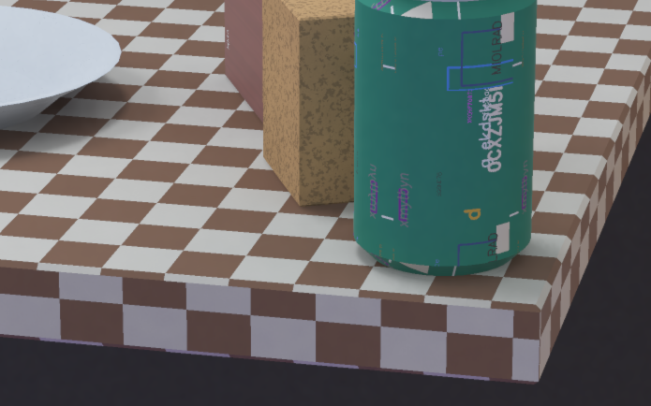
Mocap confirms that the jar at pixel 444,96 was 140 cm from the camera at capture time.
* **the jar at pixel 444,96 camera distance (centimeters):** 140
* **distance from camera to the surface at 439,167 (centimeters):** 141.2
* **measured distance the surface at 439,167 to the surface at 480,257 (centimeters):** 5.1
